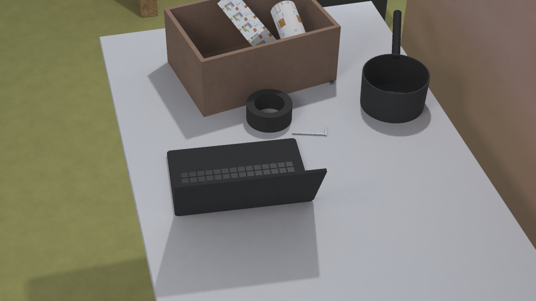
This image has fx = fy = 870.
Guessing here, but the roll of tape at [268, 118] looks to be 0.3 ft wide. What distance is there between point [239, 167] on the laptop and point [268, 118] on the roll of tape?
Around 0.5 ft, point to point.
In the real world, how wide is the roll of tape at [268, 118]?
It measures about 0.4 ft.
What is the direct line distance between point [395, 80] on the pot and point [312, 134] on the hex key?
approx 1 ft
